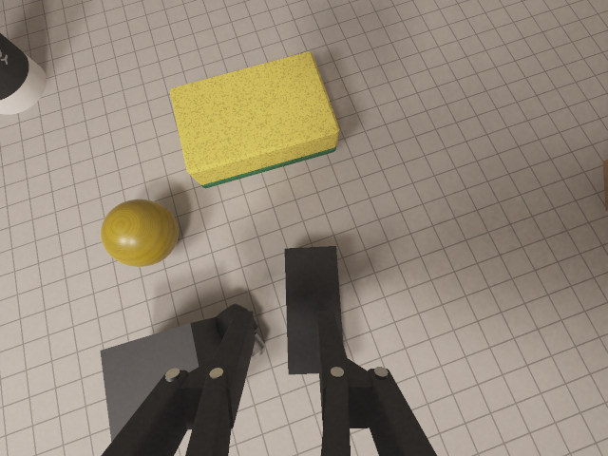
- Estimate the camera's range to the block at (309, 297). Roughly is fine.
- Somewhere near 0.18 m.
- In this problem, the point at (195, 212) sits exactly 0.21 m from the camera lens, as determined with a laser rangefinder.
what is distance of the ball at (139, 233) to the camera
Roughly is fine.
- It's 0.17 m away.
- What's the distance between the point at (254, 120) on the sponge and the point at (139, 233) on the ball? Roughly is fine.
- 0.1 m
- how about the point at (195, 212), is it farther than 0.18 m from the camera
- Yes
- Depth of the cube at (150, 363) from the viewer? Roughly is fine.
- It's 0.14 m away.
